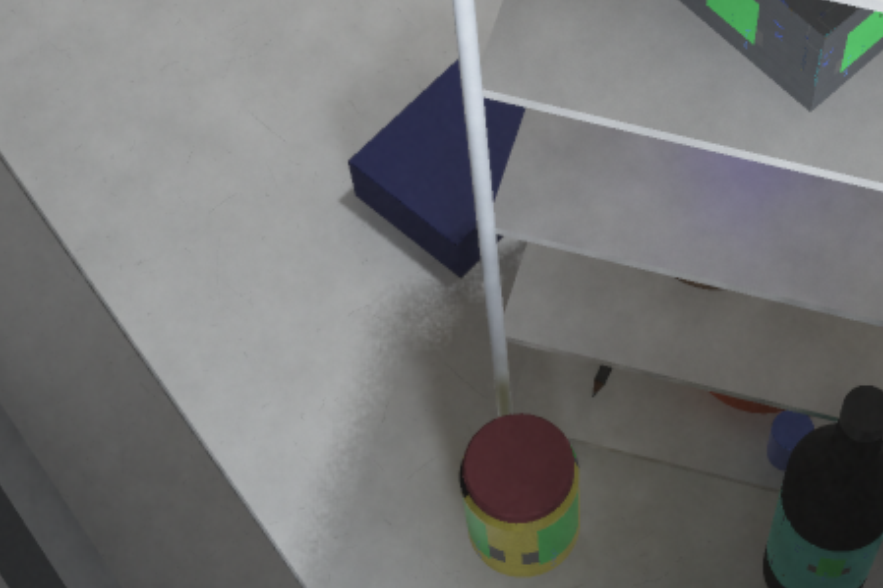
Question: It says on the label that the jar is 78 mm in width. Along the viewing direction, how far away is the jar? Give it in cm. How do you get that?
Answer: Actual span = 7.8 cm (from the question)
Endpoints: (463, 495), (579, 495)
Apparent span = 579 - 463 = 116 px
Focal length ≈ 1880 px
Distance = focal length × actual span / apparent span = 1880 × 7.8 / 116 = 126.4 cm
